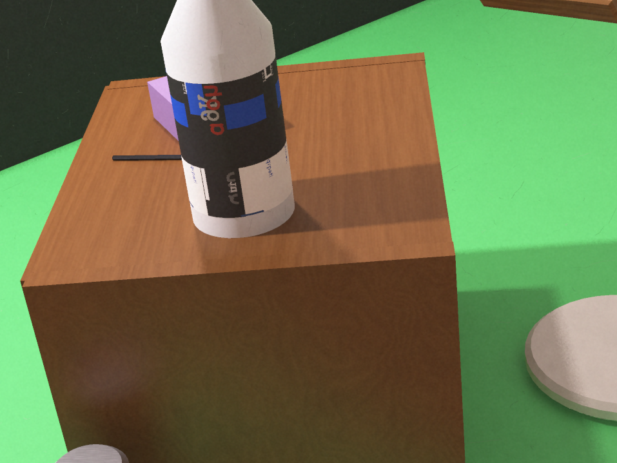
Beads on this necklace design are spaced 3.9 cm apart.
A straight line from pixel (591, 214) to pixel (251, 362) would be 55.4 cm long.
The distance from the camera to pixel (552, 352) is 95.8 cm.
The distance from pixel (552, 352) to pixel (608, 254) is 18.8 cm.
